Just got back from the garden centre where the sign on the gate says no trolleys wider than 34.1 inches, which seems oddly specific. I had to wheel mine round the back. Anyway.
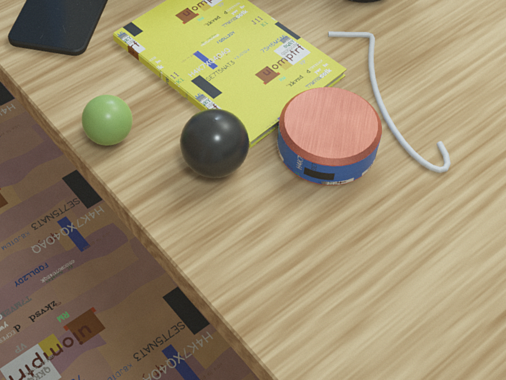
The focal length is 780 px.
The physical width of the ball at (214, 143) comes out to 2.2 inches.
